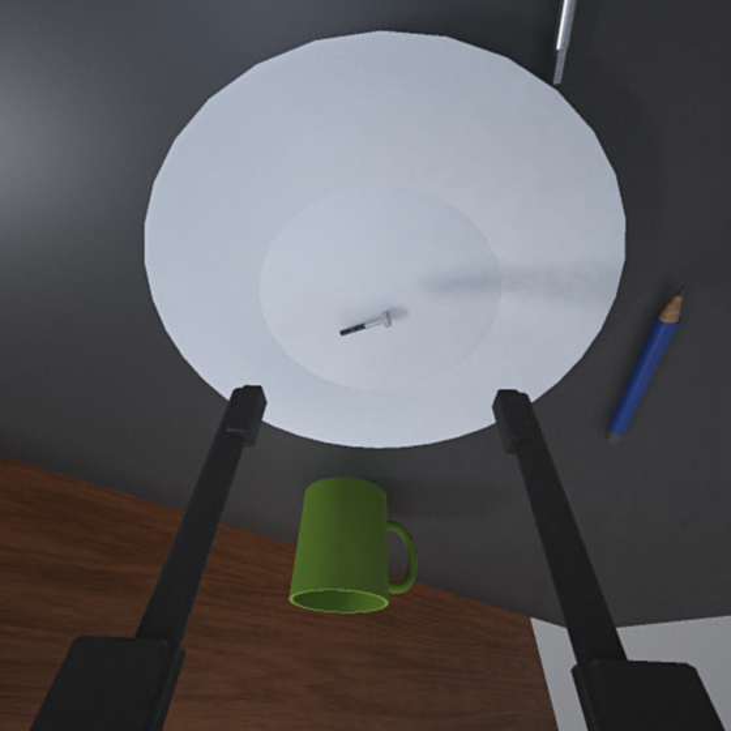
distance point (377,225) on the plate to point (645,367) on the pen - 19.6 centimetres
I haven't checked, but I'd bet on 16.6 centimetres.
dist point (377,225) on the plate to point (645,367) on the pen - 19.6 centimetres
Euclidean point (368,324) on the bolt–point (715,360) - 23.4 centimetres
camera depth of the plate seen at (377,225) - 17.2 centimetres
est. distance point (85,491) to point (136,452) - 23.4 centimetres
